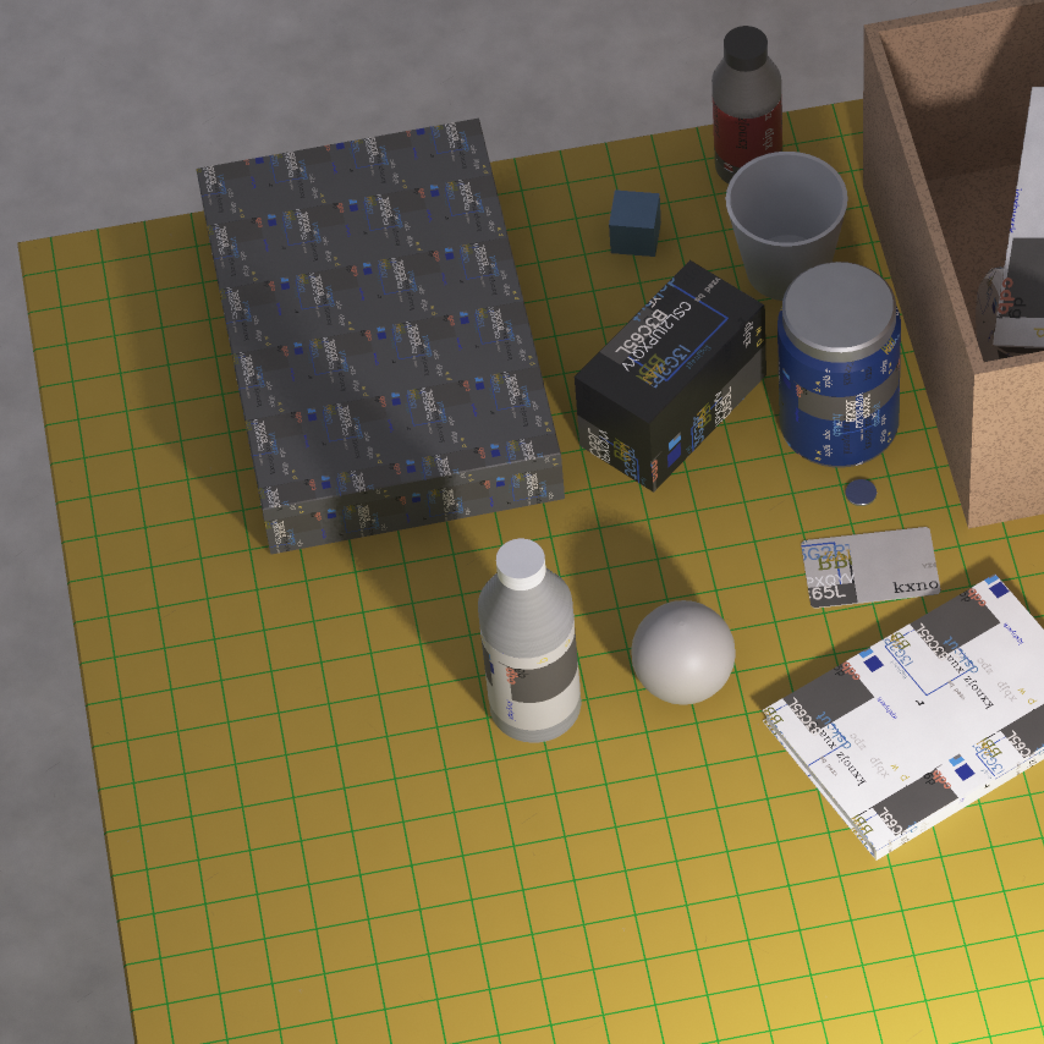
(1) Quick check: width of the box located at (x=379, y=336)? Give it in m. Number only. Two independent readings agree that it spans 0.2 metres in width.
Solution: 0.2
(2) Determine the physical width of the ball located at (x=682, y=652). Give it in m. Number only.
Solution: 0.07
